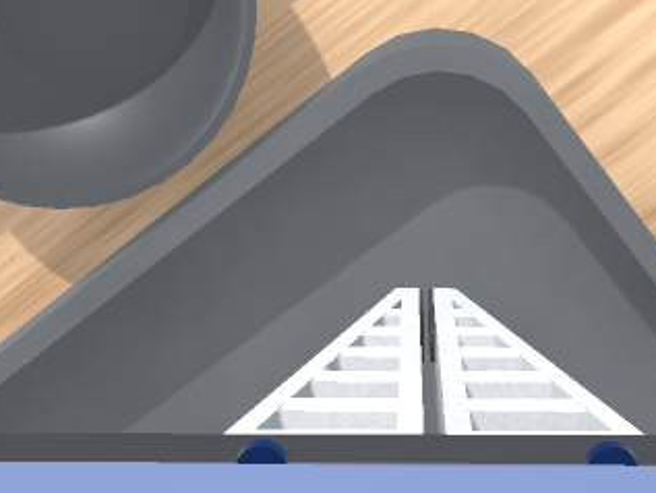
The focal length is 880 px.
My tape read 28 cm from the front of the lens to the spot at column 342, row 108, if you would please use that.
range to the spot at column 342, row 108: 28 cm.
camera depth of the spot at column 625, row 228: 28 cm.
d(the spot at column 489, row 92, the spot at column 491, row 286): 8 cm.
